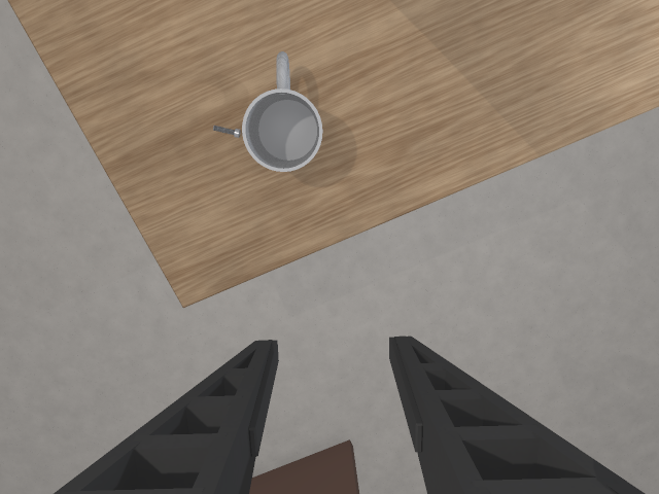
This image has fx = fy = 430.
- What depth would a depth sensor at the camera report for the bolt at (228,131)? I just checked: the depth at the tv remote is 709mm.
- around 473mm
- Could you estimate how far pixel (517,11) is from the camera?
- around 461mm
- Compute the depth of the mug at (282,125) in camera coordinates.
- around 477mm
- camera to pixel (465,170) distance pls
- around 504mm
